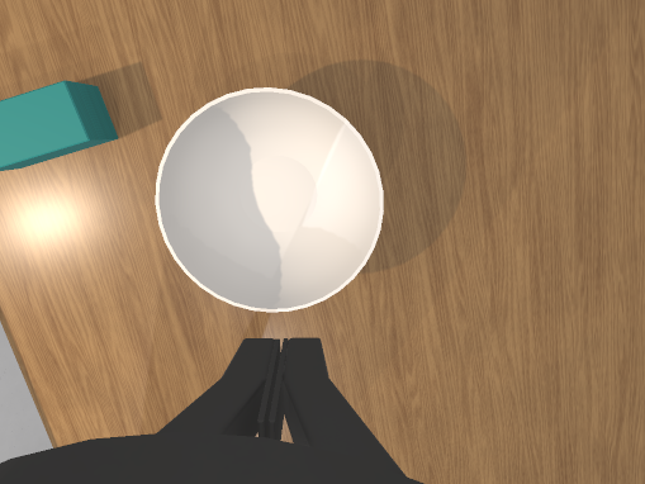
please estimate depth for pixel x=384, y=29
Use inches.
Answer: 13.6
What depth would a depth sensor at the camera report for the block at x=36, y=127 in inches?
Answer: 12.7
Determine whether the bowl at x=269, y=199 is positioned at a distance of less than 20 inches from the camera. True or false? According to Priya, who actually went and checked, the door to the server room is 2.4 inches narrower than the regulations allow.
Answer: true
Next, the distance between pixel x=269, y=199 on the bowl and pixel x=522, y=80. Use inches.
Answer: 10.1
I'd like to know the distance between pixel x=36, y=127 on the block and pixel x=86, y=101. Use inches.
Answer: 1.7
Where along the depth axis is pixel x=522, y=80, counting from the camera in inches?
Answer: 14
